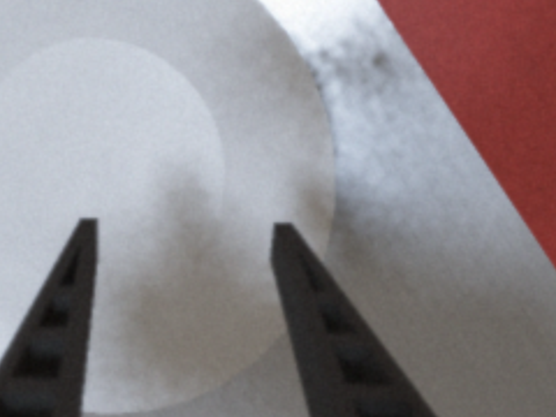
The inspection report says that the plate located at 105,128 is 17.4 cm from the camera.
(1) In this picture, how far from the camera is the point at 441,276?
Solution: 18.3 cm
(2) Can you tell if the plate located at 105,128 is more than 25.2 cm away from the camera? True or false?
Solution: False
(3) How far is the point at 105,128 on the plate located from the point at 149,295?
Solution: 4.5 cm
